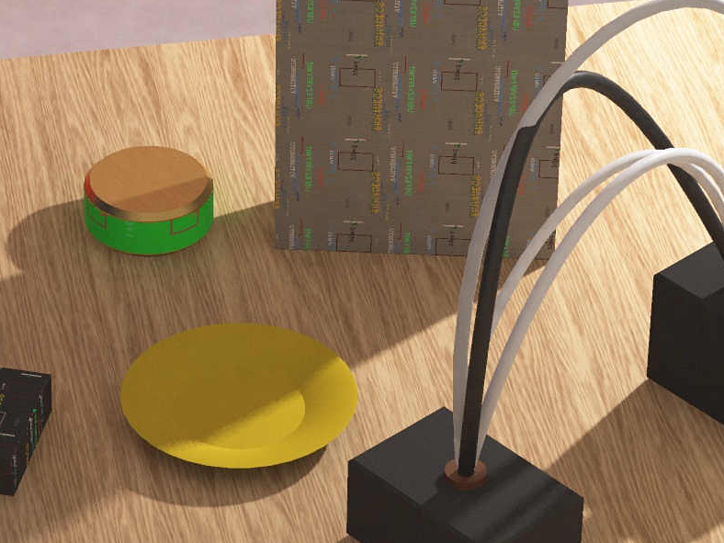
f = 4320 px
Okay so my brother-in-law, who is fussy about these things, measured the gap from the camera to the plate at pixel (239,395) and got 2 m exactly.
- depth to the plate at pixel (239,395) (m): 2
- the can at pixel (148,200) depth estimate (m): 2.09
